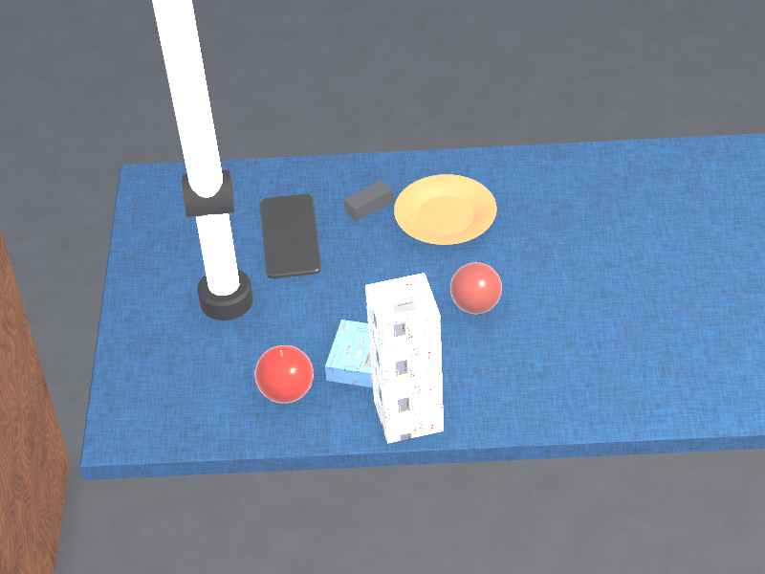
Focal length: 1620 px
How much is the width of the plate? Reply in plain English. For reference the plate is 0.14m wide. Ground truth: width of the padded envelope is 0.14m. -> The plate has a width of 0.14m.
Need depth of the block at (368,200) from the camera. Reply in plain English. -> The camera sees the block at (368,200) at a depth of 2.24m.
